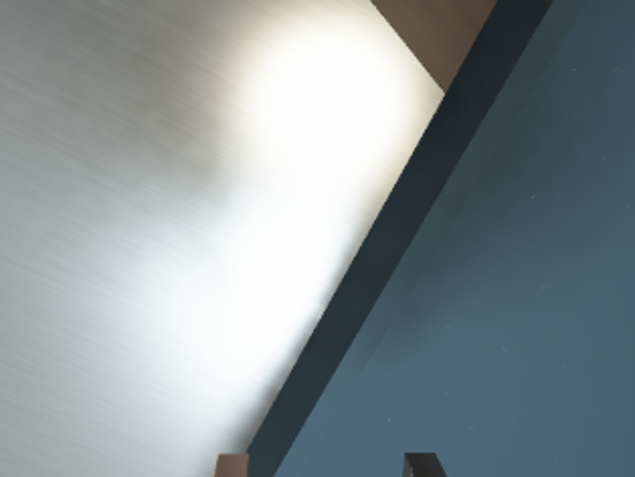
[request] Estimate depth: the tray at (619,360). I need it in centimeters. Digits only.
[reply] 13.2
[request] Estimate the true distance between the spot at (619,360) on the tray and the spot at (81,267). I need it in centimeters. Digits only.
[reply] 11.5
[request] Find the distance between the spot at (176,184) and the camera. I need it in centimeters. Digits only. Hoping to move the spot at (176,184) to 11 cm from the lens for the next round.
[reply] 11.9
